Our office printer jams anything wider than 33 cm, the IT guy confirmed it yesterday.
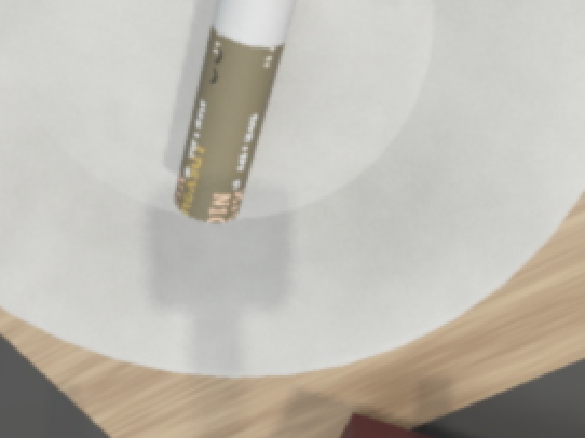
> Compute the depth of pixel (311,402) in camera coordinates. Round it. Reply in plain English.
Approximately 28 cm.
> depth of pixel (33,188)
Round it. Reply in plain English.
23 cm.
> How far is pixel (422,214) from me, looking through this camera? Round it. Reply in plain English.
About 22 cm from the camera.
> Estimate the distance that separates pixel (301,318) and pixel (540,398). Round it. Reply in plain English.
It's about 9 cm.
